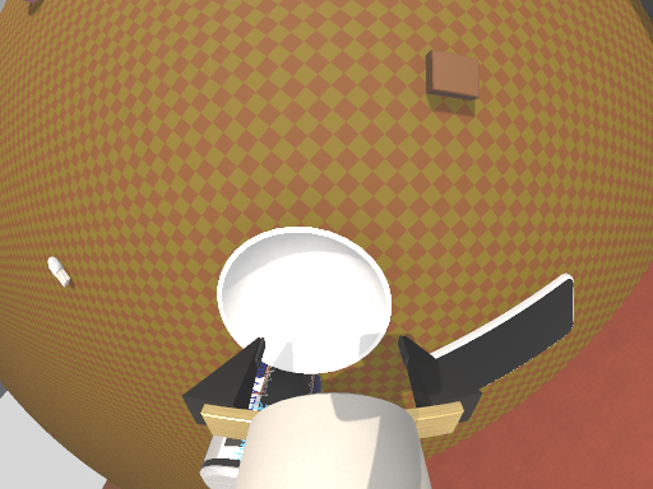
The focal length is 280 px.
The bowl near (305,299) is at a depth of 18.4 cm.
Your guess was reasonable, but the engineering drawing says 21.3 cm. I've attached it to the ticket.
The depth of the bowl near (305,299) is 21.3 cm.
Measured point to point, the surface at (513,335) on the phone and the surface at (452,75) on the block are 23.6 cm apart.
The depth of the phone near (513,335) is 21.7 cm.
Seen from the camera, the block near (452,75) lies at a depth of 14.1 cm.
